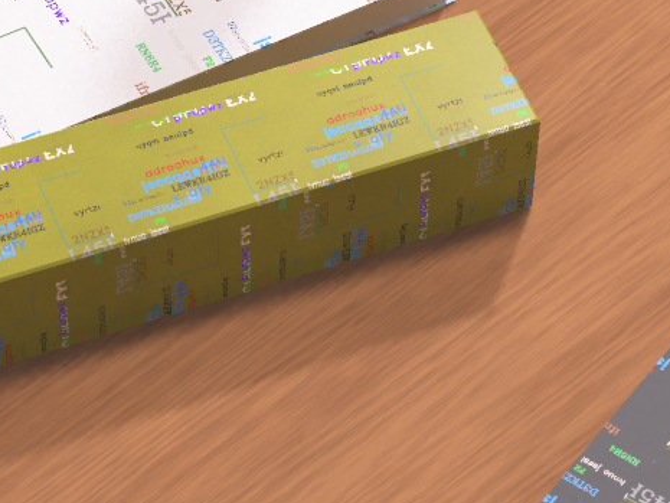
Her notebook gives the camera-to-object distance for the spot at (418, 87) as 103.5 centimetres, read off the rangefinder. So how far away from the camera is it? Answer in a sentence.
The camera is 103.5 centimetres from the spot at (418, 87).
